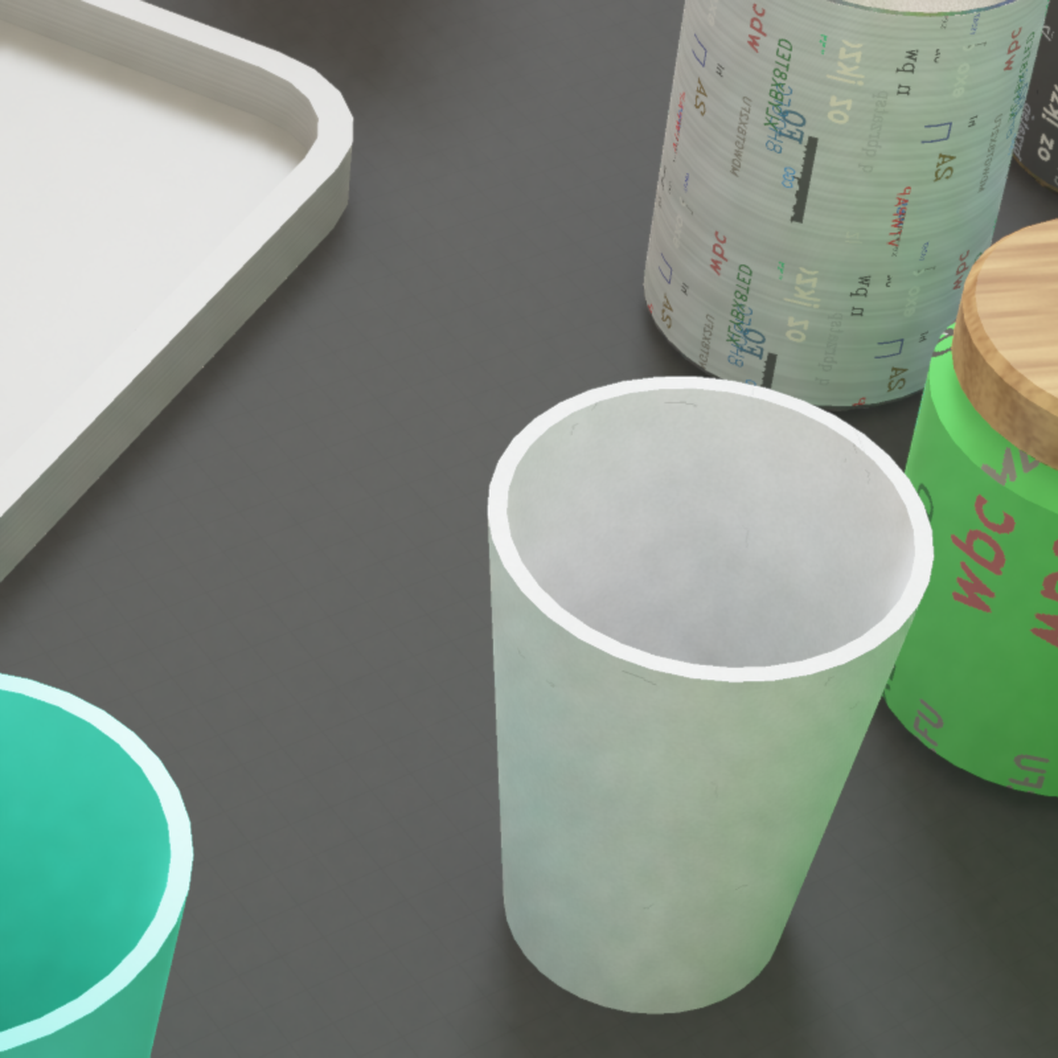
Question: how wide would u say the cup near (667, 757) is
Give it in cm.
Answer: 6.5 cm

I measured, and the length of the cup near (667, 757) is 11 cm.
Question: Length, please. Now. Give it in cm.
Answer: 11 cm

